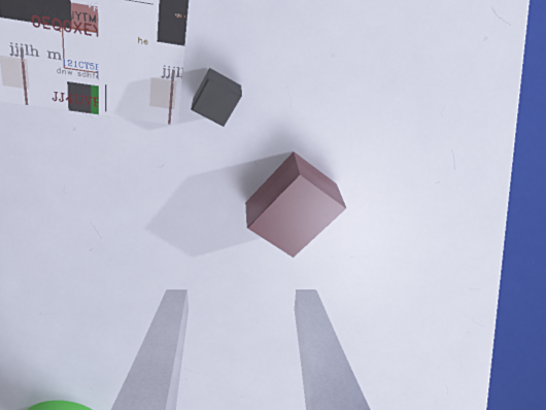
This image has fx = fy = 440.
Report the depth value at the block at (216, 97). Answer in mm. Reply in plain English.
I'd say 278 mm.
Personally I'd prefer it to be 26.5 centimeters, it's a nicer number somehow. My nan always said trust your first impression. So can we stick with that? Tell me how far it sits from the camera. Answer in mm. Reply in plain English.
It's about 278 mm away.
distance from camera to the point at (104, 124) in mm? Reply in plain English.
Roughly 306 mm.
